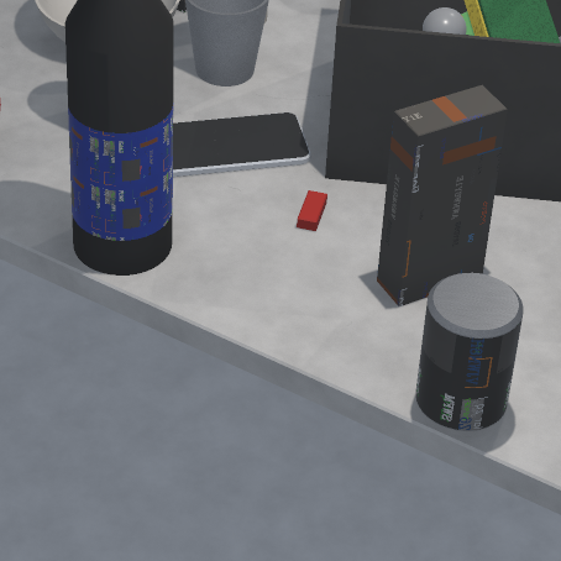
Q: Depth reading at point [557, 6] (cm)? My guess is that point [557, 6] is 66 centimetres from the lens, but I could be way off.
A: 179 centimetres
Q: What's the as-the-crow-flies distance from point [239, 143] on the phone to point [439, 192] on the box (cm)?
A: 28 centimetres
